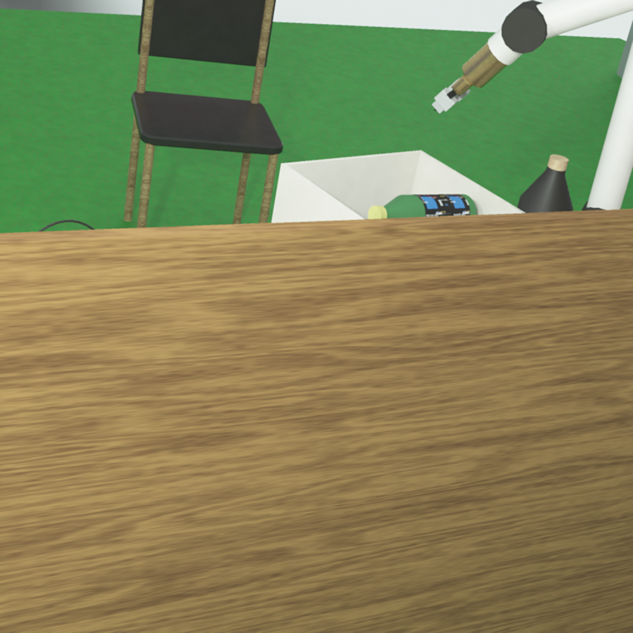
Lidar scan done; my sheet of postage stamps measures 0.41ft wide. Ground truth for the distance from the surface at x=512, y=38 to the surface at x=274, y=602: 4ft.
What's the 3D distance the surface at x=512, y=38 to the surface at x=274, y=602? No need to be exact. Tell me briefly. Straight line: 4ft.
